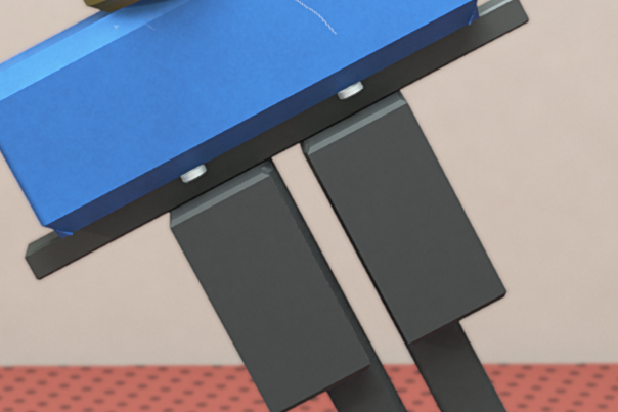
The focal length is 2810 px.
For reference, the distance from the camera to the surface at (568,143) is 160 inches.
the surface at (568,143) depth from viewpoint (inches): 160
